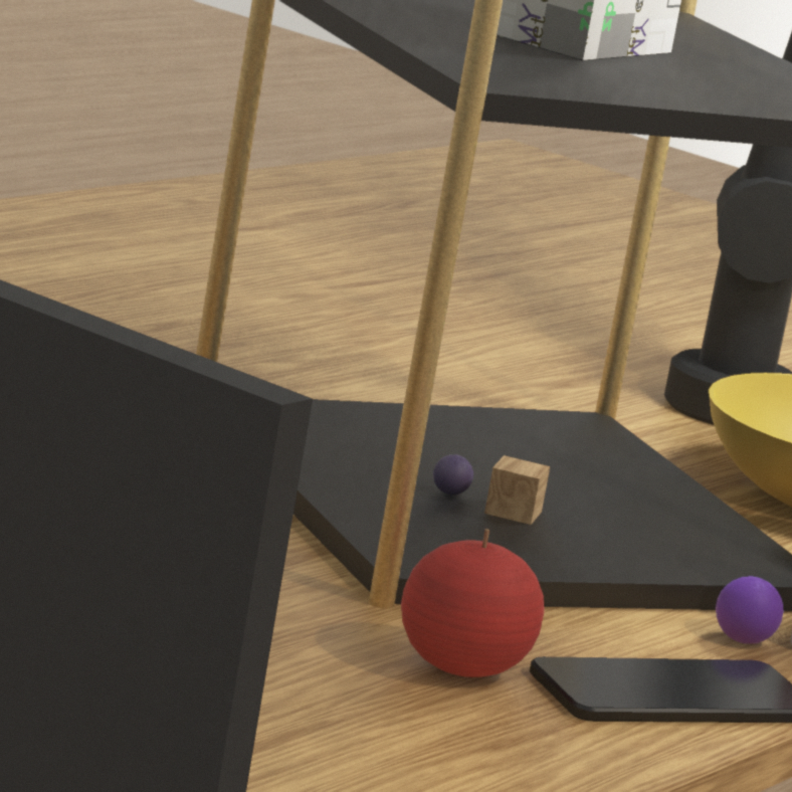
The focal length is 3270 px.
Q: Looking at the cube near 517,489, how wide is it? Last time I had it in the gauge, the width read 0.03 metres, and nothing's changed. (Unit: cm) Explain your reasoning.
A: Physical span = 3.0 cm (your figure)
Answer: 3.0 cm
